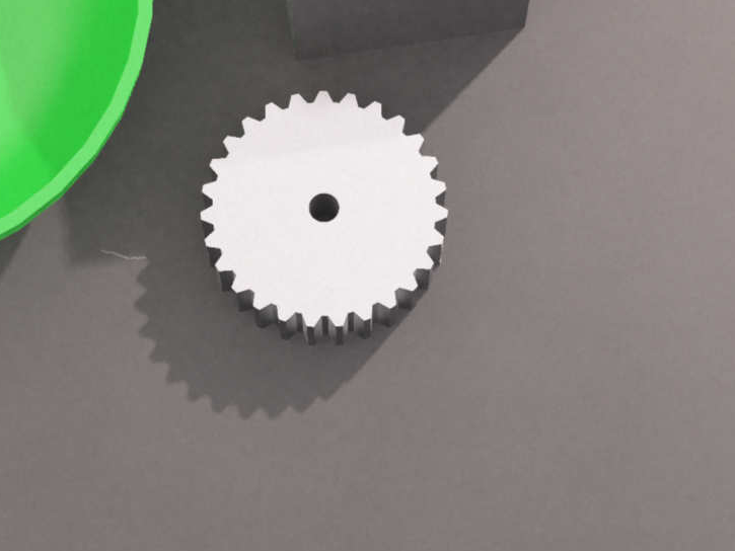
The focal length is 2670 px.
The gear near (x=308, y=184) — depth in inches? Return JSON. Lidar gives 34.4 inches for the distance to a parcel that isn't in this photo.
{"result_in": 22.9}
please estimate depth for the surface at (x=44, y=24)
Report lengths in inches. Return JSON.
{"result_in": 23.8}
